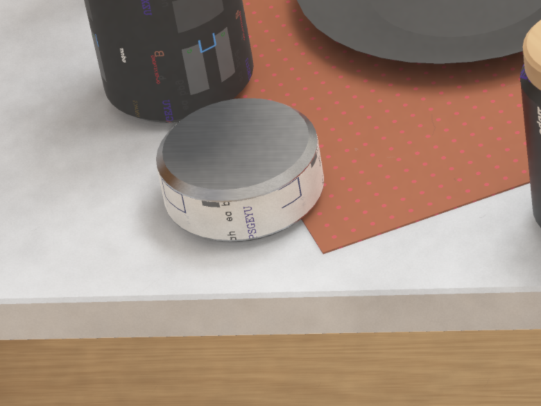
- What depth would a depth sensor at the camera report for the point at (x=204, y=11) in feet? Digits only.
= 4.3
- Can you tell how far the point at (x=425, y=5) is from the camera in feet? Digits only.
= 4.6
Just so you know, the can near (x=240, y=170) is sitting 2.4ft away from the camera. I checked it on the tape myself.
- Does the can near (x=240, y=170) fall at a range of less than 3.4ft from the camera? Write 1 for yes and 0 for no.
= 1
